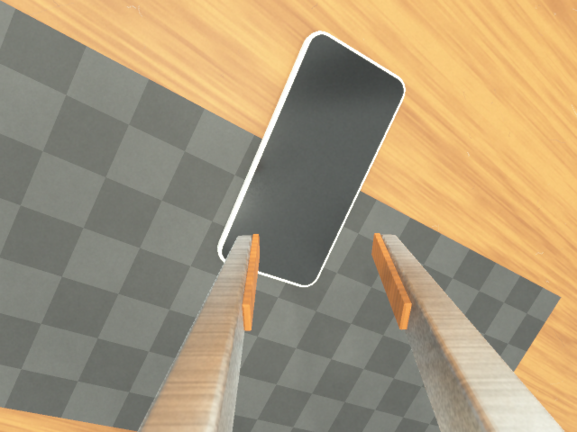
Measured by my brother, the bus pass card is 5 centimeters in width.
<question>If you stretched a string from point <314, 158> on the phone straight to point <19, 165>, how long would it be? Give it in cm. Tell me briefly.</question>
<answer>The vector from point <314, 158> on the phone to point <19, 165> has a length of 17 centimeters.</answer>
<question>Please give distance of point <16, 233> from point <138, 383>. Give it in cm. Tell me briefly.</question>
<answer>The segment joining point <16, 233> and point <138, 383> has a length of 12 centimeters.</answer>
